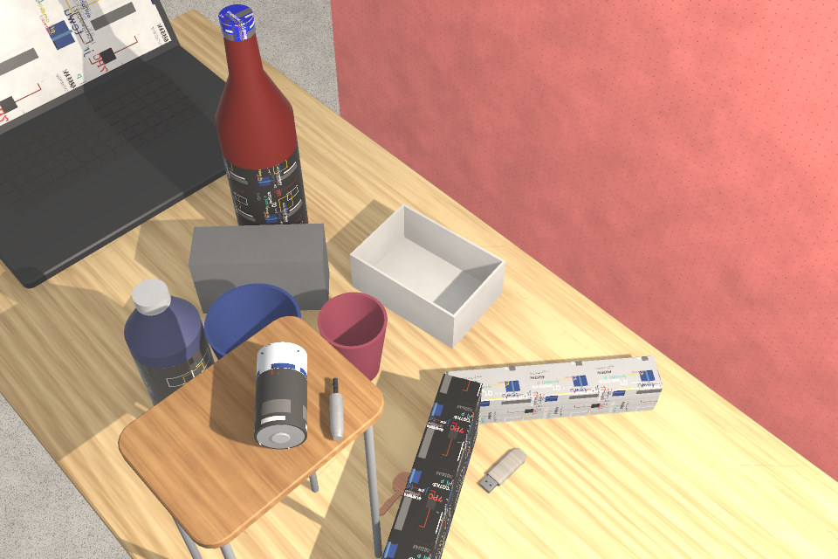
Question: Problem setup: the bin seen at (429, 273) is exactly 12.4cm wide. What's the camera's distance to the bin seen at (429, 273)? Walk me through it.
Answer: Physical size = 12.4 cm (your figure)
Opposite edges: (369, 236), (486, 309)
Size in pixels = sqrt((486 - 369)^2 + (309 - 236)^2) = 138 px
Focal length: about 910 px
Depth = focal length * physical size / size in pixels = 910 * 12.4 / 138 = 81.8 cm
